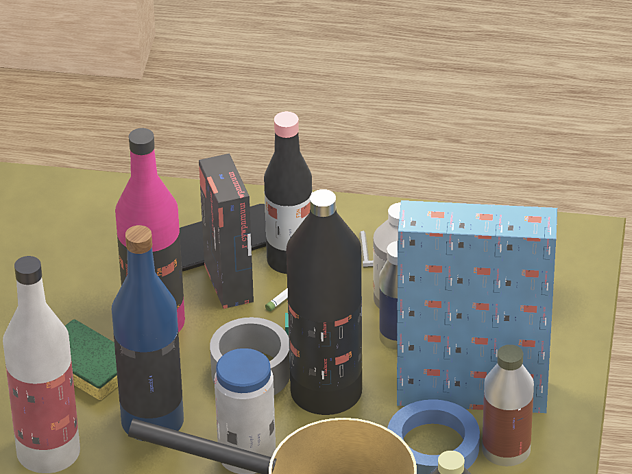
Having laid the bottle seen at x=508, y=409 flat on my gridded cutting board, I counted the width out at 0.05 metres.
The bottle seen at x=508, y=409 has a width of 0.05 metres.
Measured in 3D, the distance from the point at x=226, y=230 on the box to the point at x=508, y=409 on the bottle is 0.38 metres.
